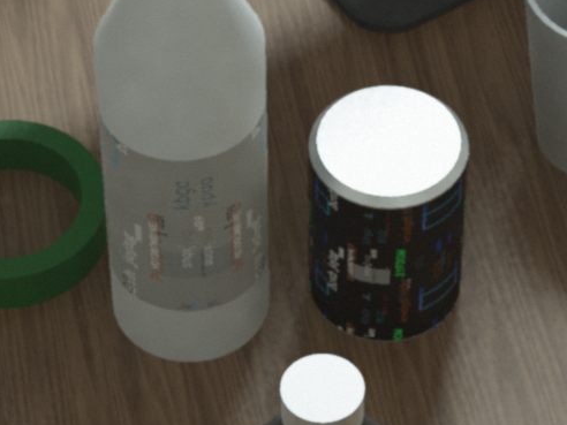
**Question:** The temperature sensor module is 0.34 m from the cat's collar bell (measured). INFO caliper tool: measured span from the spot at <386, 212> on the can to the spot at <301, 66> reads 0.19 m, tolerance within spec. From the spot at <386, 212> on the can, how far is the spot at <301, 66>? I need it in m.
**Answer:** 0.19 m.

